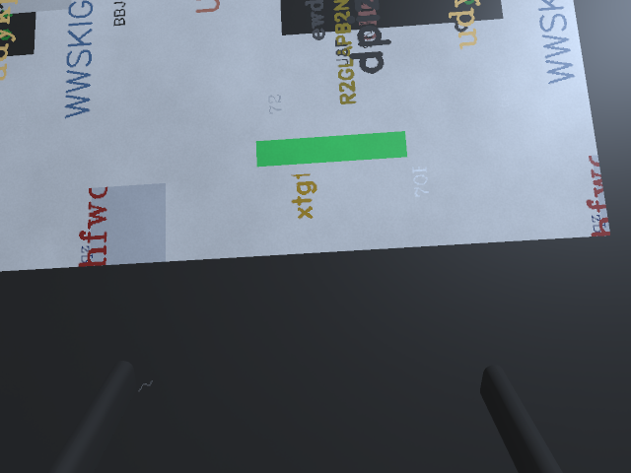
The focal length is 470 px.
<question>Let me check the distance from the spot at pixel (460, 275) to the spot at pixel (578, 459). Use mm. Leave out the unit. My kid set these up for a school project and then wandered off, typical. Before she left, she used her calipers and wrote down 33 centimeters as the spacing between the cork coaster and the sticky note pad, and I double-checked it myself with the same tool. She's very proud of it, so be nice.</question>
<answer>75</answer>
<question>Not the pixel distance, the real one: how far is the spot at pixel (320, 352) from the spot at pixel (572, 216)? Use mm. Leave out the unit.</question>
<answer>109</answer>
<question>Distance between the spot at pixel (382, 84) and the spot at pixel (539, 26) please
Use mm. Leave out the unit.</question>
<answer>69</answer>
